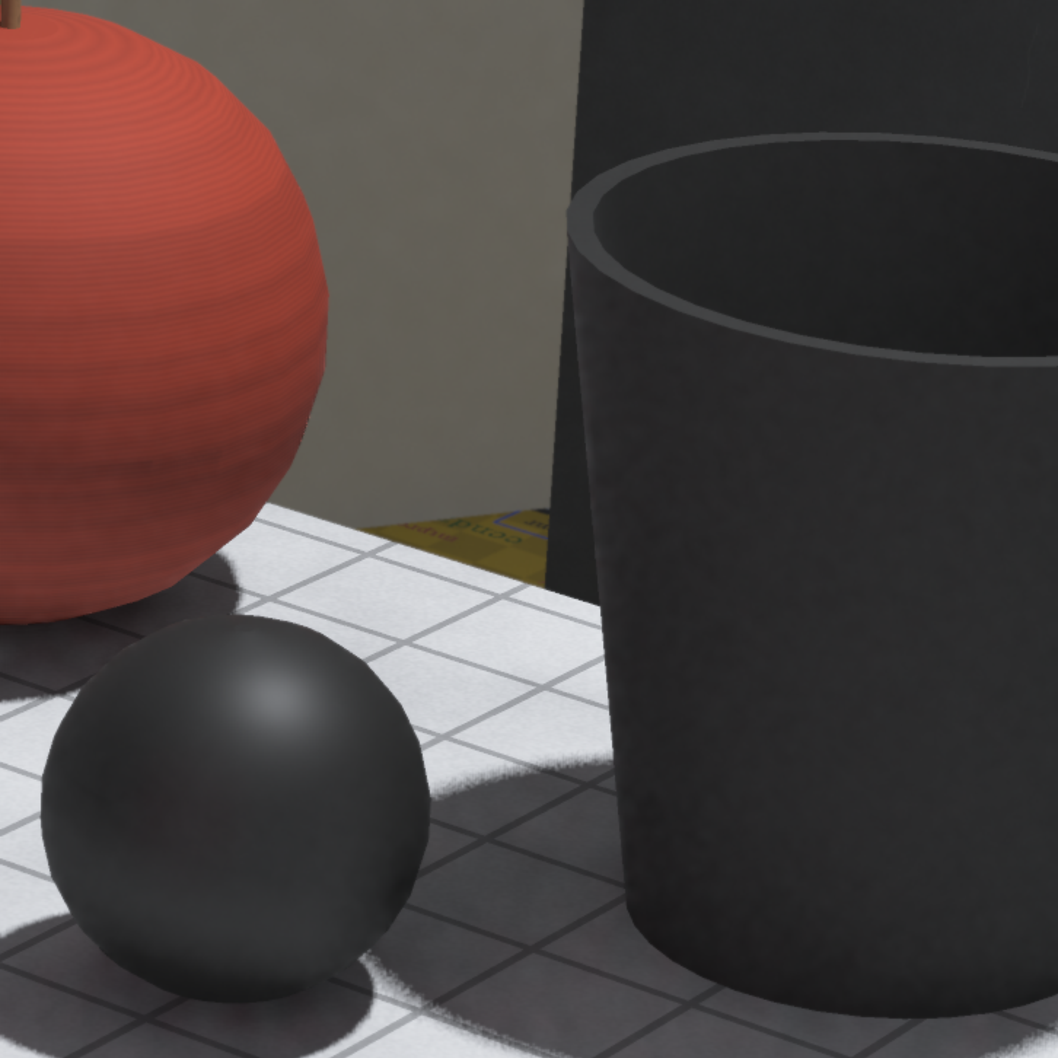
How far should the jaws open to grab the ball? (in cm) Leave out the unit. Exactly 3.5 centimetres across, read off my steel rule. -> 3.5
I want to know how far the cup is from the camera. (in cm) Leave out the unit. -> 52.8
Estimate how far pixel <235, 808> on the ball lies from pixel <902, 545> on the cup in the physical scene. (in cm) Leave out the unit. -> 6.4
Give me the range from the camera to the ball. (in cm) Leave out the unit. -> 52.4
